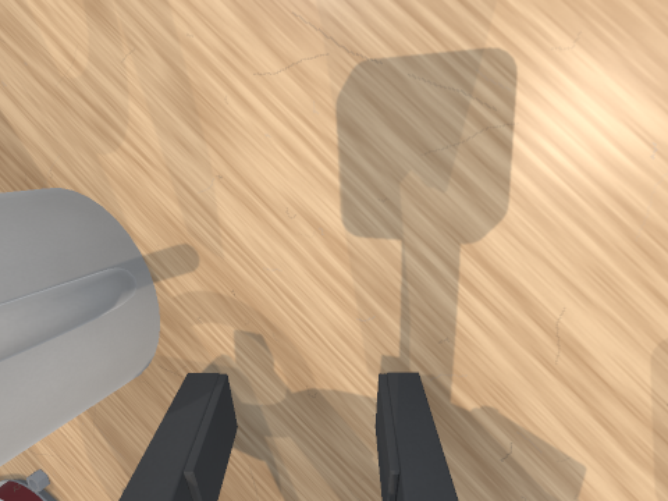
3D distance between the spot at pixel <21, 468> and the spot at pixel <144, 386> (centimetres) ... 13.3
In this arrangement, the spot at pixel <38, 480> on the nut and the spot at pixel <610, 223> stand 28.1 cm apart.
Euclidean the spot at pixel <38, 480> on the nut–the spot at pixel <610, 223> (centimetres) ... 28.1
